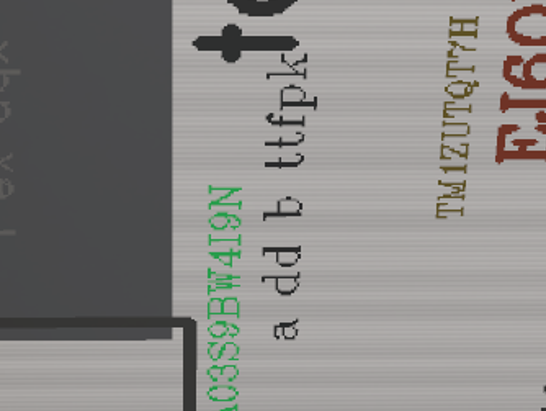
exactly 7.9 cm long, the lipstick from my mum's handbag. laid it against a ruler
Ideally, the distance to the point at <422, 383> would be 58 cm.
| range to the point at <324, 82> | 24.6 cm |
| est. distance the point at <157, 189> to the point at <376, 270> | 2.4 cm |
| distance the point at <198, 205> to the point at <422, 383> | 3.2 cm |
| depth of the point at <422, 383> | 26.8 cm |
